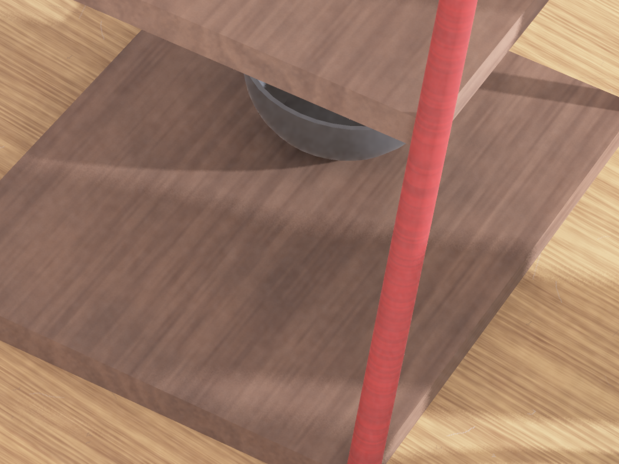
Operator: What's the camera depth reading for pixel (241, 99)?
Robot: 1.97 metres
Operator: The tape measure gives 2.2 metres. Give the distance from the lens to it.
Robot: 2.2 metres
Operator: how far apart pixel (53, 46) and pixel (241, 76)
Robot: 0.12 metres
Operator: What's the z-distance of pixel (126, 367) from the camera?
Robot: 2.02 metres
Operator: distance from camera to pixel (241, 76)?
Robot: 2.22 metres
